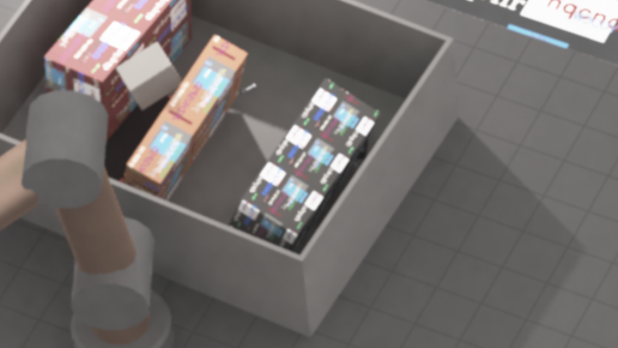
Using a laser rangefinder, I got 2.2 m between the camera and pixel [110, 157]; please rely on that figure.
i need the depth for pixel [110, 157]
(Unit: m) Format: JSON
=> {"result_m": 2.2}
